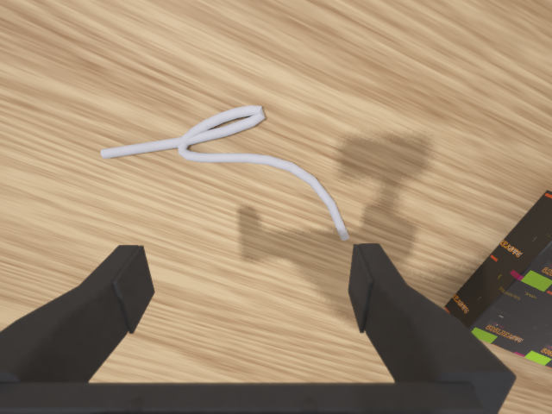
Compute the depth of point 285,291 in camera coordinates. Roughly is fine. 25 cm
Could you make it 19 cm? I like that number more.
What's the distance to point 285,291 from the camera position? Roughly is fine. 25 cm
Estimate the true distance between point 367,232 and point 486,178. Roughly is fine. 9 cm
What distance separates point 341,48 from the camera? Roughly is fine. 18 cm
